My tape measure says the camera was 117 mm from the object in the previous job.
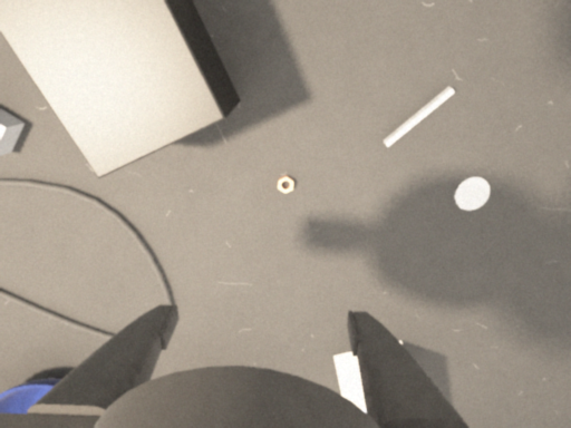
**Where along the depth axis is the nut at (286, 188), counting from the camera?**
Maybe 250 mm.

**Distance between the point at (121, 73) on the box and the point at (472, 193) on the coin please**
roughly 226 mm

